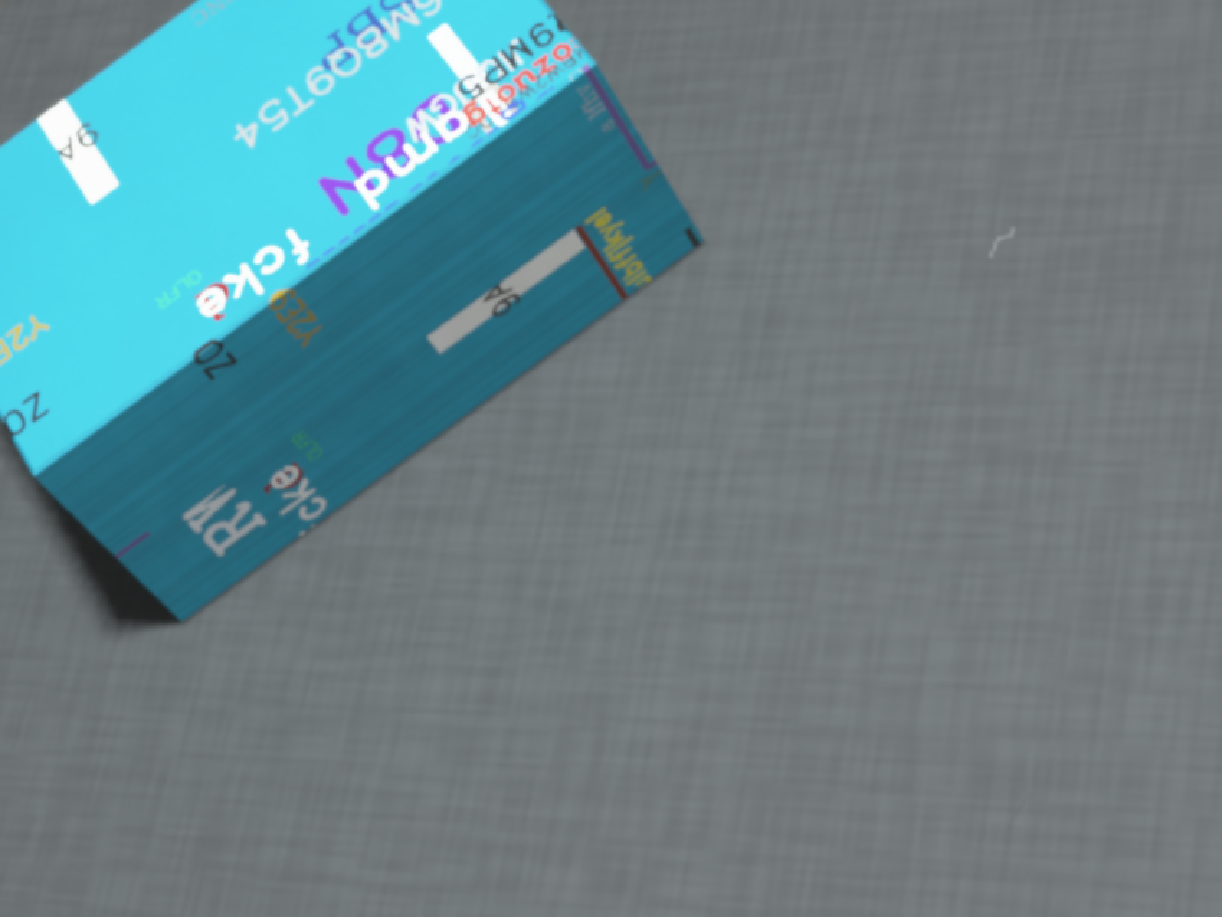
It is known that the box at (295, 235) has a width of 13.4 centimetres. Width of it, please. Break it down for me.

True size ≈ 13.4 cm (given)
No estimate is needed, so the answer is 13.4 cm.
